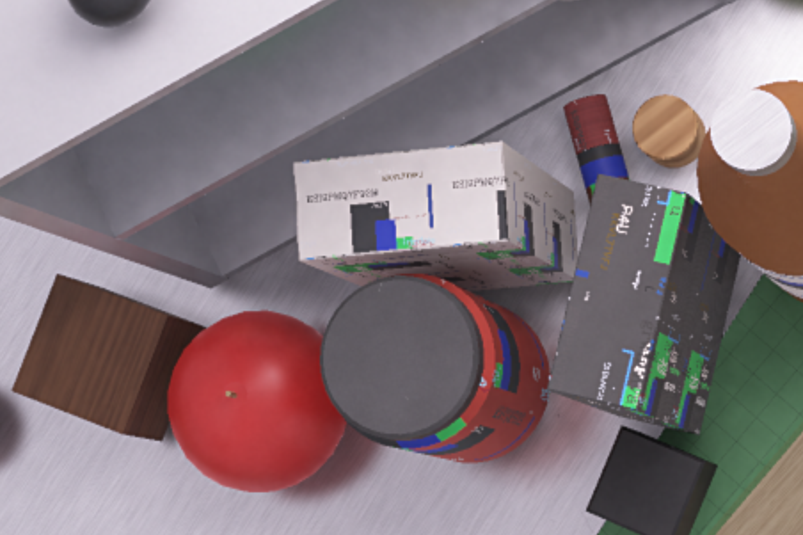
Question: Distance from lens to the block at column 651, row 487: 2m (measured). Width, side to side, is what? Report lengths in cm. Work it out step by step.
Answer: Distance ~ 200.0 cm (your figure)
Edge pixels: (604, 468), (699, 508)
Size in the image = sqrt((699 - 604)**2 + (508 - 468)**2) = 103 px
Focal length ~ 3170 px
Real size = distance * size in the image / focal length = 200.0 * 103 / 3170 = 6.5 cm
